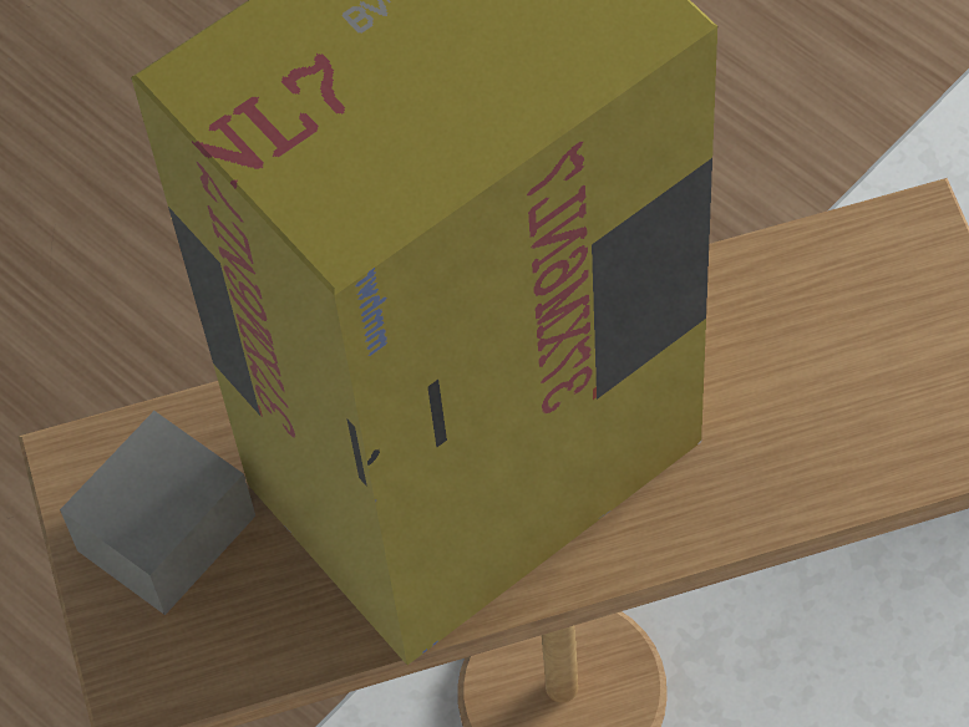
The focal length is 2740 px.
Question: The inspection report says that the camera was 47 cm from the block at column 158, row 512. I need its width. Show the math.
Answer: Depth = 47.0 cm (your figure)
Edges: (105, 461), (214, 560)
Apparent size = √((214 − 105)² + (560 − 461)²) = 147 px
True size = depth × apparent size / focal length = 47.0 × 147 / 2740 = 2.5 cm
